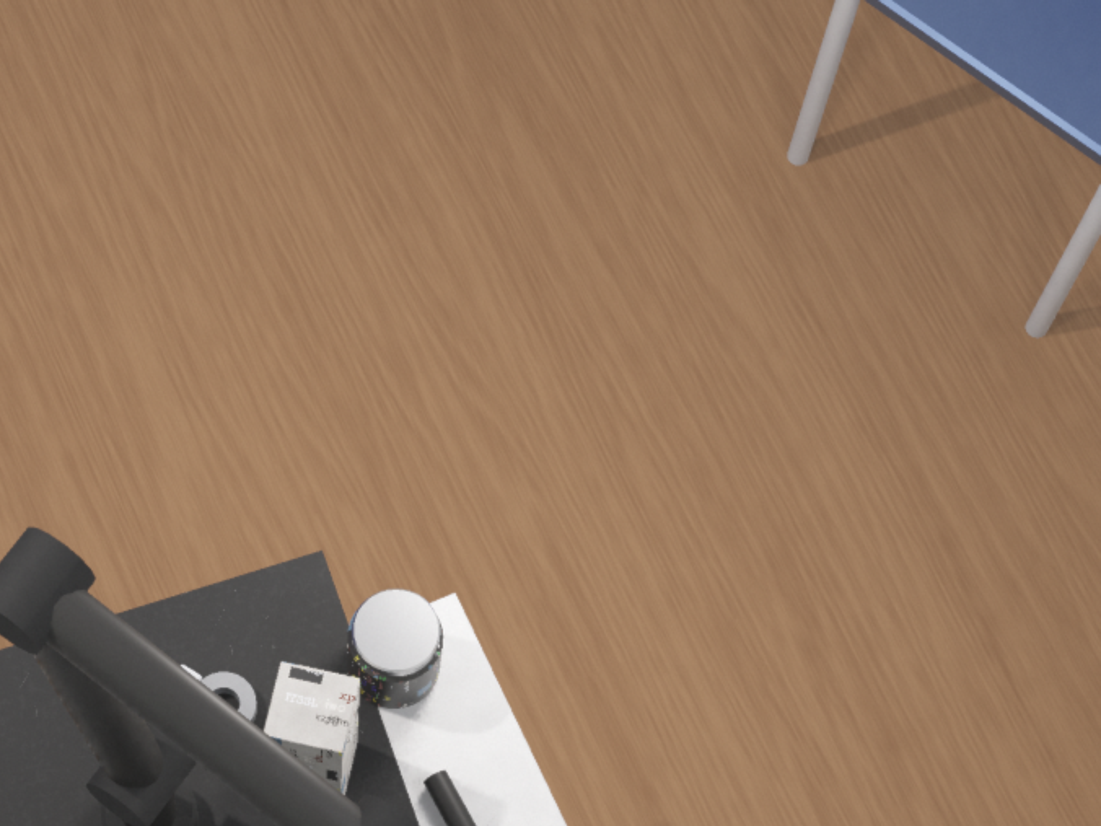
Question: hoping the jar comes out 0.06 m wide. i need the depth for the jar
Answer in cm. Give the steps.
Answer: Actual span ≈ 8.8 cm
Edge pixels: (347, 648), (442, 648)
Apparent span = 442 − 347 = 95 px
Focal length ≈ 2890 px
Distance from the camera = focal length × actual span ÷ apparent span = 2890 × 8.8 ÷ 95 = 267.7 cm
